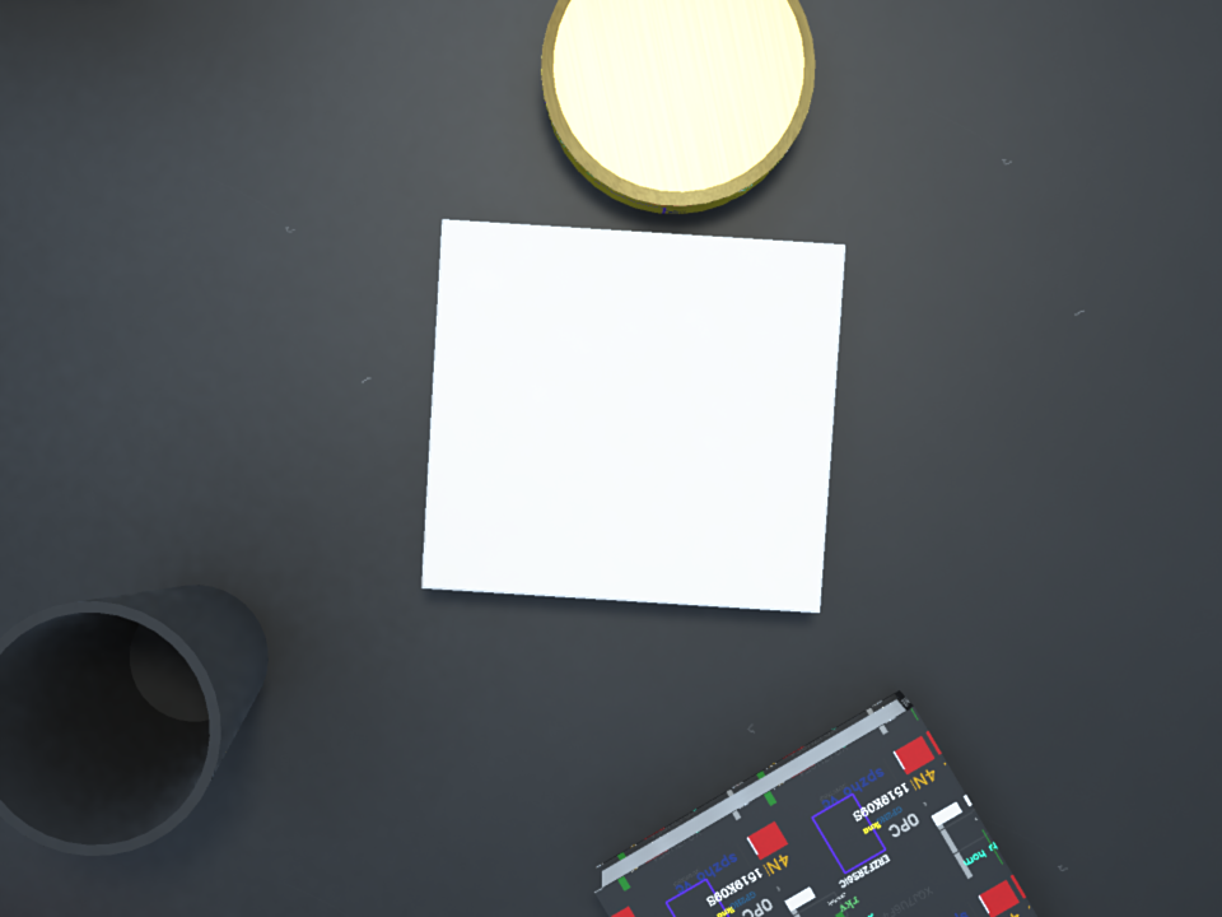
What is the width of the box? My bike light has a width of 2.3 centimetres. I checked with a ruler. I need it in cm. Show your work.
Distance from the camera ~ 50.5 cm
Edges: (432, 403), (832, 428)
Apparent size = sqrt((832 - 432)**2 + (428 - 403)**2) = 401 px
Focal length ~ 1610 px
Actual size = distance from the camera * apparent size / focal length = 50.5 * 401 / 1610 = 12.6 cm
